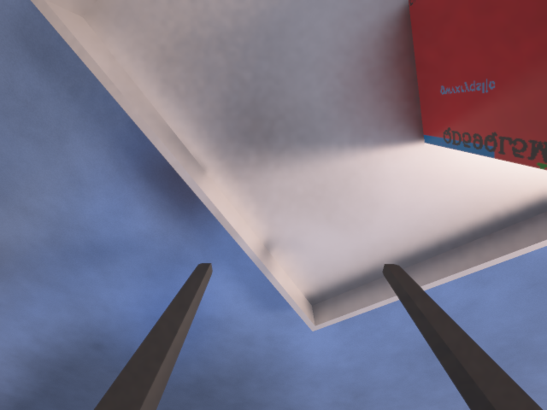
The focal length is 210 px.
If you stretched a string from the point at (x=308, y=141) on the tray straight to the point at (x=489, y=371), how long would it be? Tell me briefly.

Somewhere around 10.6 centimetres.

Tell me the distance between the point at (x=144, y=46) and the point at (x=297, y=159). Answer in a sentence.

My estimate is 8.9 centimetres.

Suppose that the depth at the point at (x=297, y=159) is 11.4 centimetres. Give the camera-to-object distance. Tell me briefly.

11.4 centimetres, going by the figure you gave.

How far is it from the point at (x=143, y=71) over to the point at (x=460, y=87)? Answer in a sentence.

I get 13.5 centimetres.

